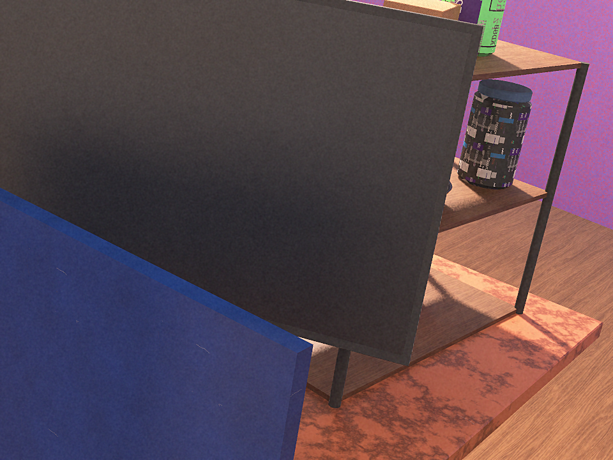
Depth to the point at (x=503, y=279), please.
~355.4 centimetres

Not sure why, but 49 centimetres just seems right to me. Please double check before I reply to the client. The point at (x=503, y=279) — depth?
~355.4 centimetres

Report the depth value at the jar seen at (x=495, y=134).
~132.2 centimetres

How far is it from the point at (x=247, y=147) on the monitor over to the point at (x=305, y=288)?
~16.9 centimetres

